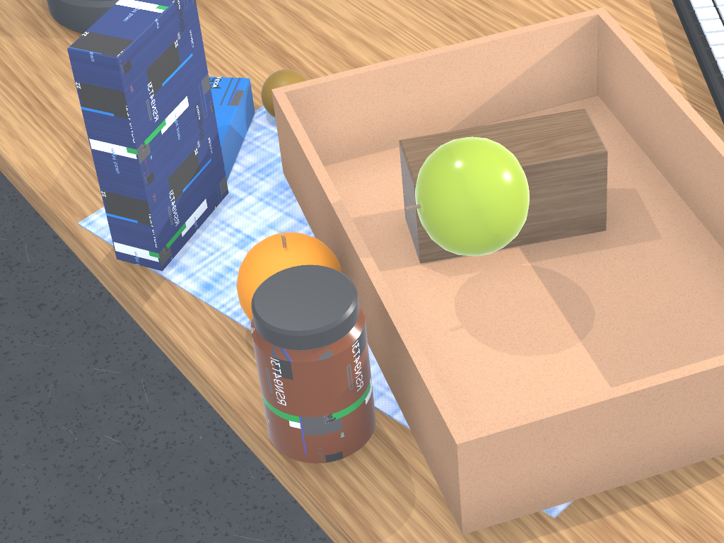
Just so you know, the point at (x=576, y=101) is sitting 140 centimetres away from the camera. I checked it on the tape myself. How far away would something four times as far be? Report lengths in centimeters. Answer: 560 centimetres.
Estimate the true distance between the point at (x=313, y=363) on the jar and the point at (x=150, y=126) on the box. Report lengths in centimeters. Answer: 27.3 centimetres.
